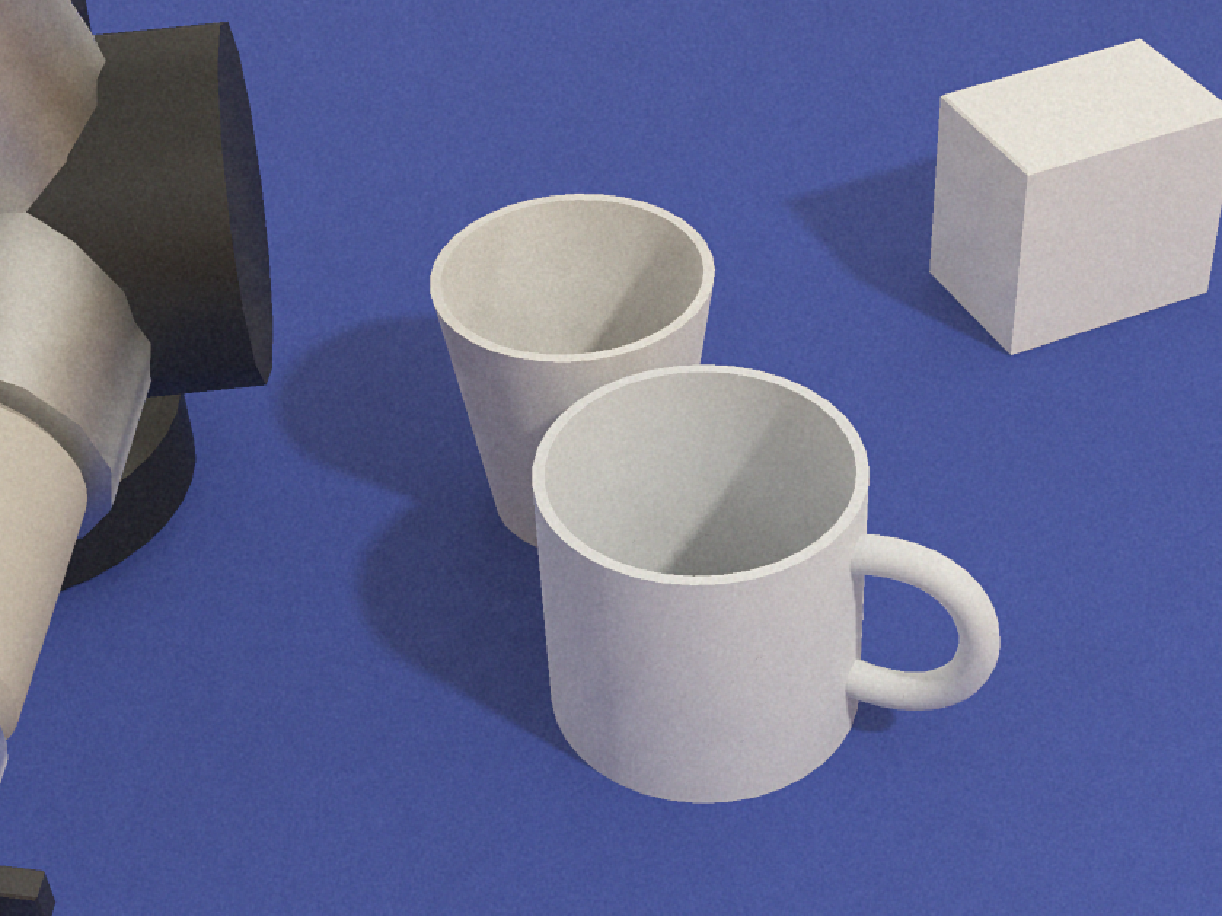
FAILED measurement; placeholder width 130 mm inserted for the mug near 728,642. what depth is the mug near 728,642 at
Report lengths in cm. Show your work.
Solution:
Physical span ~ 9.3 cm
Endpoints: (548, 656), (867, 502)
Span in pixels = sqrt((867 - 548)**2 + (656 - 502)**2) = 354 px
Focal length ~ 2180 px
Distance from the camera = focal length * physical span / span in pixels = 2180 * 9.3 / 354 = 57.3 cm
